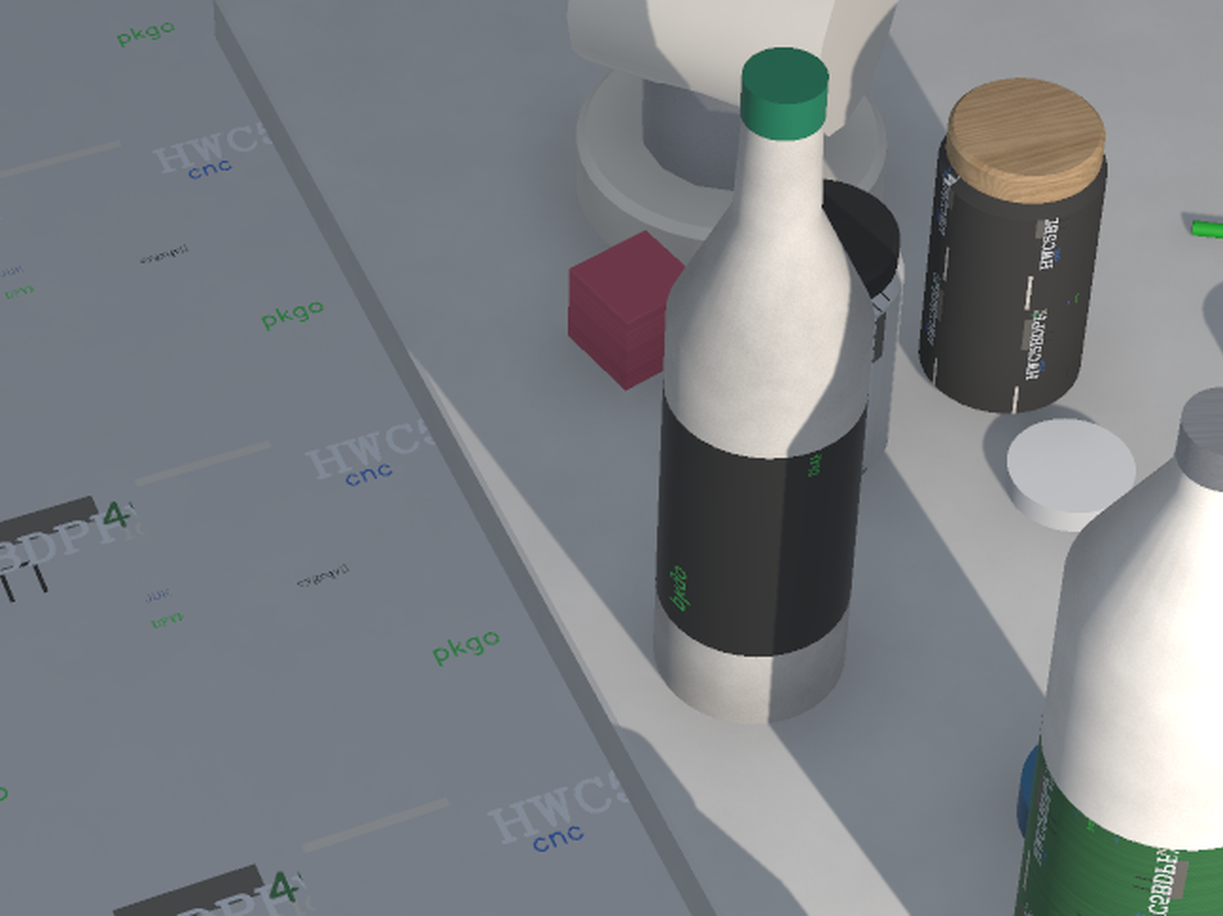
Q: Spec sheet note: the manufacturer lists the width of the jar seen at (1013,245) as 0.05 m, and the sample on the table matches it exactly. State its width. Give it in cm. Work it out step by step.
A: True size ≈ 5.0 cm (as stated)
So the width is 5.0 cm.
